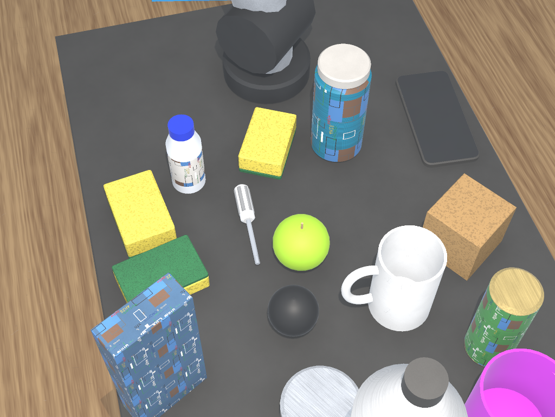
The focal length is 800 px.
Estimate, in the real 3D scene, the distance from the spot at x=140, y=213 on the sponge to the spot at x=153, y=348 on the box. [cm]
26 centimeters
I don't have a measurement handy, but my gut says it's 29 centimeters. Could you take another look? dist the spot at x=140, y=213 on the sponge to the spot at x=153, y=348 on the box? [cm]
26 centimeters
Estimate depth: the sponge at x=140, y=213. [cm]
94 centimeters
